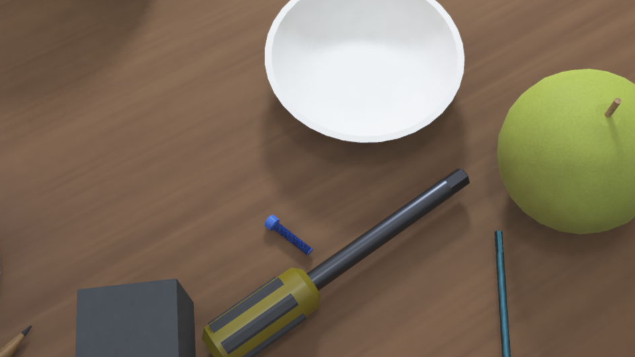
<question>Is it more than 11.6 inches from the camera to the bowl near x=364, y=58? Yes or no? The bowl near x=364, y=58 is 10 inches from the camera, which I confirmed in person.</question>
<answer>No</answer>
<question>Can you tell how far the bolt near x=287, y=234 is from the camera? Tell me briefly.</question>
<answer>That's 8.9 inches.</answer>
